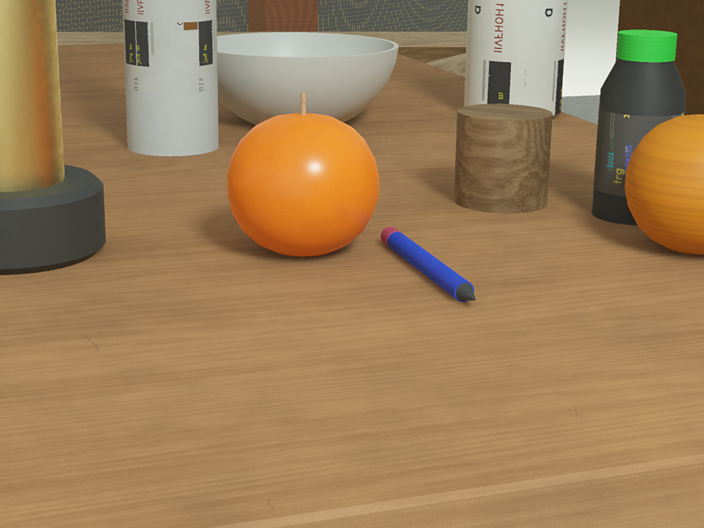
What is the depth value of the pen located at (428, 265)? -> 578 millimetres.
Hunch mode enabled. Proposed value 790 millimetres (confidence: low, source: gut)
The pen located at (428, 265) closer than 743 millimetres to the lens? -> Yes.
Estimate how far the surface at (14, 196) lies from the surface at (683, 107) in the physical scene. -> 342 millimetres.
